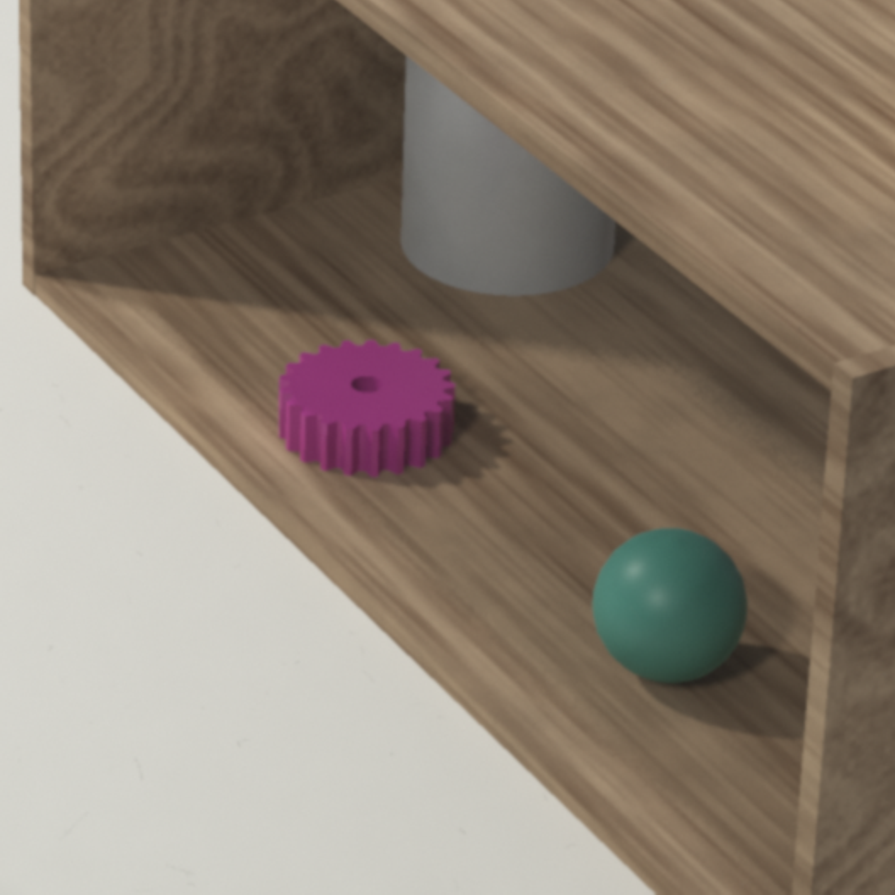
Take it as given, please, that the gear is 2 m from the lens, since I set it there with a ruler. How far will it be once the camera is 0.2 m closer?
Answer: 1.8 m.
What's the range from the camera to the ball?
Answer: 1.84 m.
